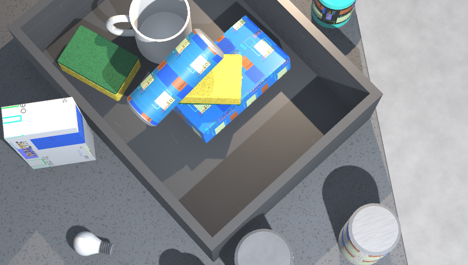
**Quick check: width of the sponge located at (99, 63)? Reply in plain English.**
Somewhere near 68 millimetres.

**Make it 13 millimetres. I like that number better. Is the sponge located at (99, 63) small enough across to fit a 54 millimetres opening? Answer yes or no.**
no

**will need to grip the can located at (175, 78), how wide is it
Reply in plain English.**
I'd say 52 millimetres.

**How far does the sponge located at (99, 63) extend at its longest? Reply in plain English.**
It comes to about 103 millimetres.

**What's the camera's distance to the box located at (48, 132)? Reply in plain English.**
The camera is 1162 millimetres from the box located at (48, 132).

